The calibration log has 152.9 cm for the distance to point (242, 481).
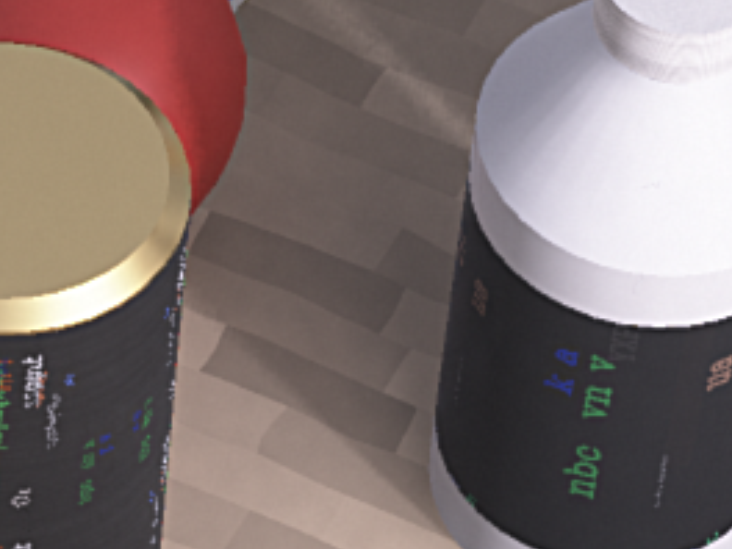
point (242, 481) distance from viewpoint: 152.9 cm
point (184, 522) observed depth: 152 cm
